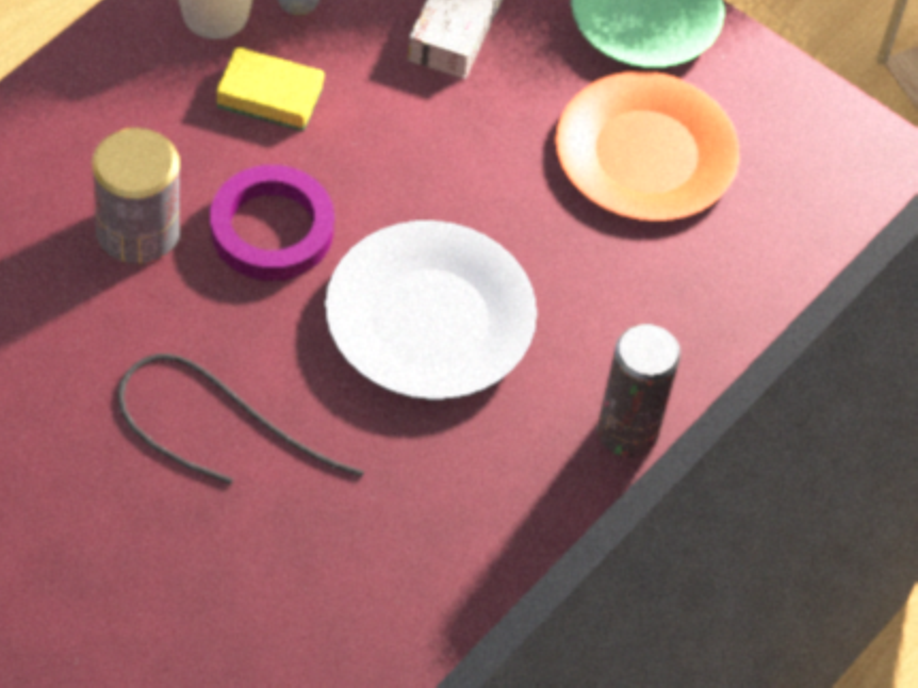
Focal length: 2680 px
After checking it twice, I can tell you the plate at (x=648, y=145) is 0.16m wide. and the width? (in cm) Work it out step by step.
Physical span = 16.0 cm (given)
No estimate is needed, so the answer is 16.0 cm.
